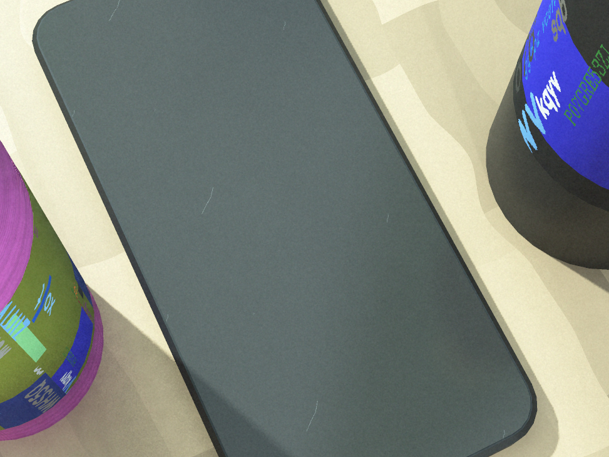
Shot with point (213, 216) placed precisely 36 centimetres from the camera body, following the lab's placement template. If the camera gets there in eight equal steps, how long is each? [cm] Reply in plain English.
That would be 4.5 centimetres.

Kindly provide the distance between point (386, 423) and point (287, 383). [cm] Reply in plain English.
I get 3.2 centimetres.

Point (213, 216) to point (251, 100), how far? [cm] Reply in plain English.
I get 4.2 centimetres.

